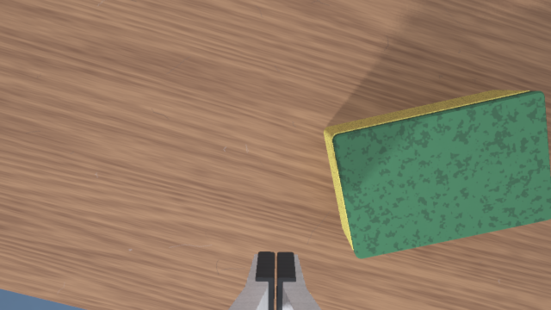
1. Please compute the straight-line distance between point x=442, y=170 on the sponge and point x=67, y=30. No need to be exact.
9 inches
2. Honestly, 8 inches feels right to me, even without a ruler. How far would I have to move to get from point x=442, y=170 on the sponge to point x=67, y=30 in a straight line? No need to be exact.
9 inches
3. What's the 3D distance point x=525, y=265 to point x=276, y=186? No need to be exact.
7 inches
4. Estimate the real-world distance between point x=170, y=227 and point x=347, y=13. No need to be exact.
7 inches
